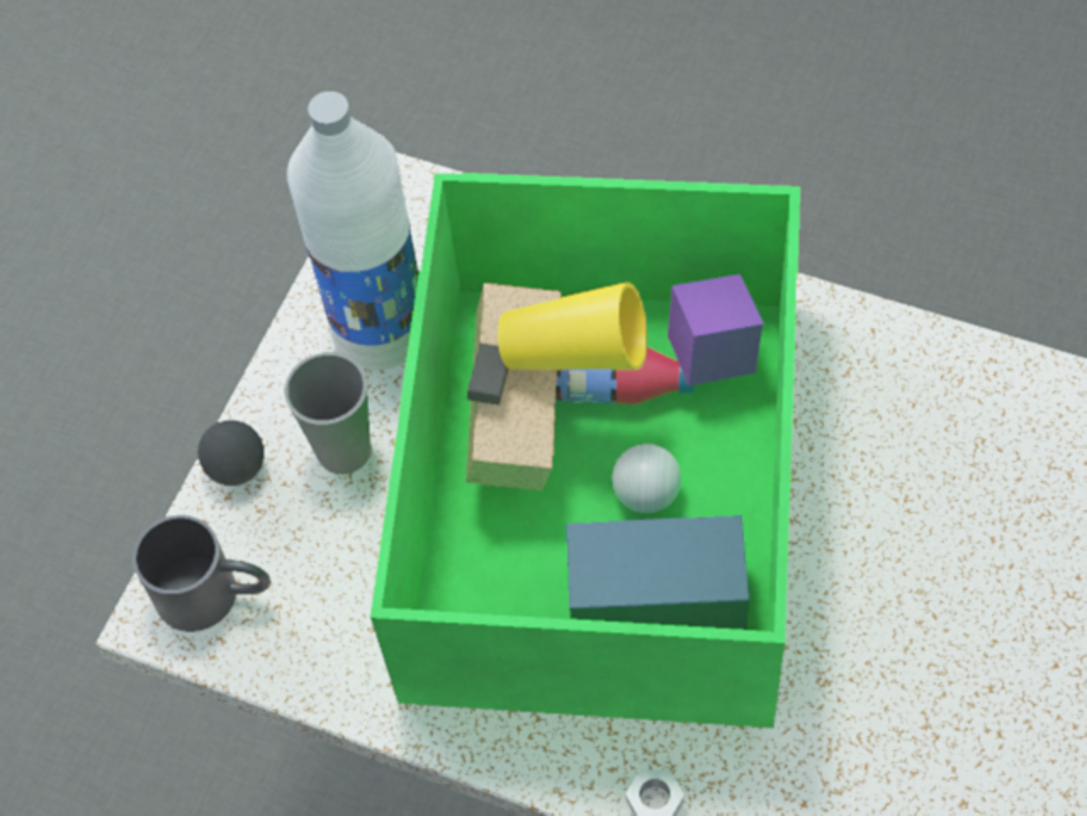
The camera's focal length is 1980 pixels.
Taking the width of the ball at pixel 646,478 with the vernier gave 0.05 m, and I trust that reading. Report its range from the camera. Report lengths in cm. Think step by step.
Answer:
Real size ≈ 5.0 cm (as stated)
Opposite edges: (613, 478), (680, 478)
Size in the image = 680 - 613 = 67 px
Distance from the camera = focal length · real size / size in the image = 1980 · 5.0 / 67 = 147.8 cm
